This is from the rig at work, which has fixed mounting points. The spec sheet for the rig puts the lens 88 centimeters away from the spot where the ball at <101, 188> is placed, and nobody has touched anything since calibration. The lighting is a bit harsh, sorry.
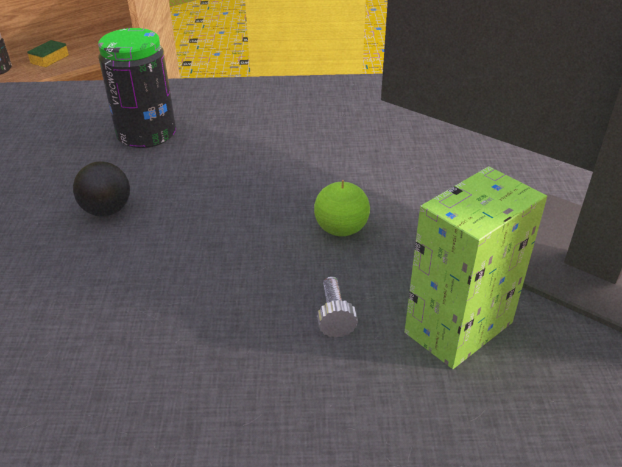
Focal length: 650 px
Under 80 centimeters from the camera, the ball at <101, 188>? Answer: nope
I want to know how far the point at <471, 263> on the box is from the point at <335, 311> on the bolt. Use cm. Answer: 17
